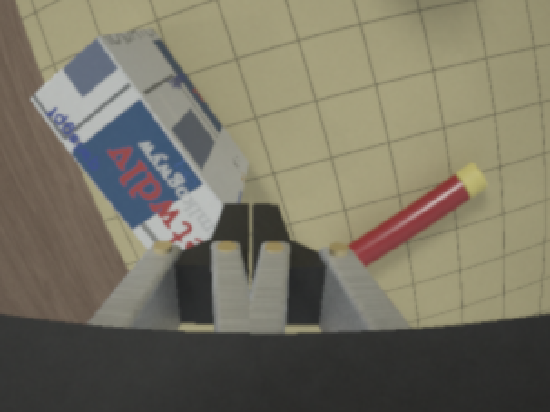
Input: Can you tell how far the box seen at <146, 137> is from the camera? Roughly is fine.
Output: The depth at the box seen at <146, 137> is 16 centimeters.
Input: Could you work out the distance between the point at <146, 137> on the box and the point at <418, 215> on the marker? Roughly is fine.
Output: Measured in 3D, the distance from the point at <146, 137> on the box to the point at <418, 215> on the marker is 15 centimeters.
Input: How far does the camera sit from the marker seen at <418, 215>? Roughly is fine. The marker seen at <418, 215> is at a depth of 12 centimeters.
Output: Seen from the camera, the marker seen at <418, 215> lies at a depth of 12 centimeters.
